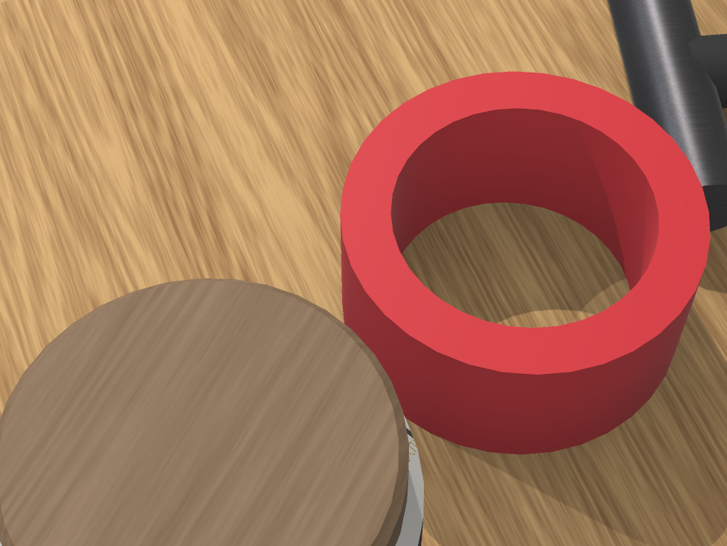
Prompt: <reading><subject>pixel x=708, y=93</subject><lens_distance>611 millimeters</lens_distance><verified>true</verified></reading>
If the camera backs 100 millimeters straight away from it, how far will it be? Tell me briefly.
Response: It works out to 711 millimeters.

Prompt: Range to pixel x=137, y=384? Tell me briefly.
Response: The depth of pixel x=137, y=384 is 369 millimeters.

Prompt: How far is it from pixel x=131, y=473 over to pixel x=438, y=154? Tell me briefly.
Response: Measured in 3D, the distance from pixel x=131, y=473 to pixel x=438, y=154 is 253 millimeters.

